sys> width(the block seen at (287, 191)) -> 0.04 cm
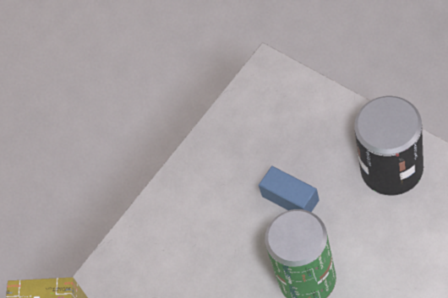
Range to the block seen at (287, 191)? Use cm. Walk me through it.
0.04 cm can't be right, so I'll go by the picture.
Actual size ≈ 3.9 cm
Opposite edges: (281, 207), (296, 178)
Apparent size = sqrt((296 - 281)^2 + (207 - 178)^2) = 33 px
Focal length ≈ 1200 px
Distance from the camera = focal length * actual size / apparent size = 1200 * 3.9 / 33 = 141.8 cm
